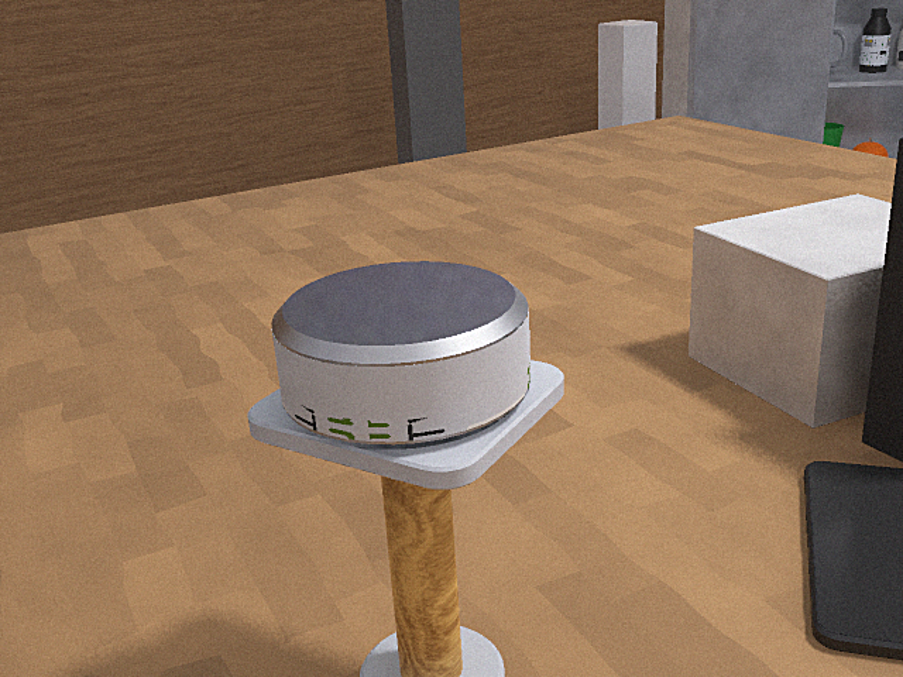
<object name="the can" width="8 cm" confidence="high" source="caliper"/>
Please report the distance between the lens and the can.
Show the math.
Physical span = 8.0 cm (from the question)
Endpoints: (277, 365), (529, 345)
Span in the image = sqrt((529 - 277)**2 + (365 - 345)**2) = 253 px
Focal length ~ 970 px
Distance from the camera = focal length * physical span / span in the image = 970 * 8.0 / 253 = 30.7 cm
